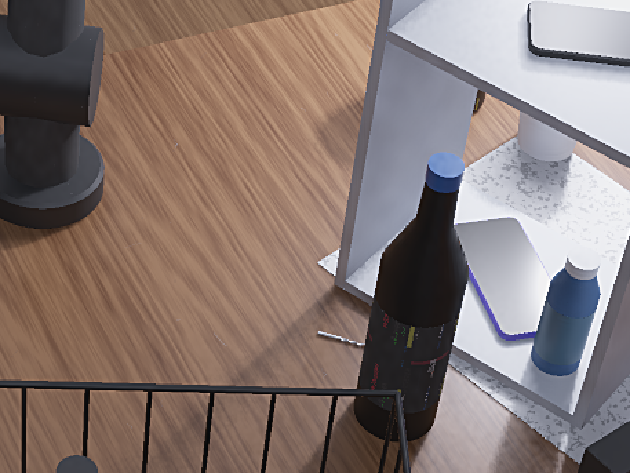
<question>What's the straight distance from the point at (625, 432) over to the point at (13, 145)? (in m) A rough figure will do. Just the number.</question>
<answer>0.6</answer>
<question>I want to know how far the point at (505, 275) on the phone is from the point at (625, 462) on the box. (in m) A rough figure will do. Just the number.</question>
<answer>0.3</answer>
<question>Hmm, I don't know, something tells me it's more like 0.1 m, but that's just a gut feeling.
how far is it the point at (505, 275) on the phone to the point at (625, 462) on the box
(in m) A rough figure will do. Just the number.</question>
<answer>0.3</answer>
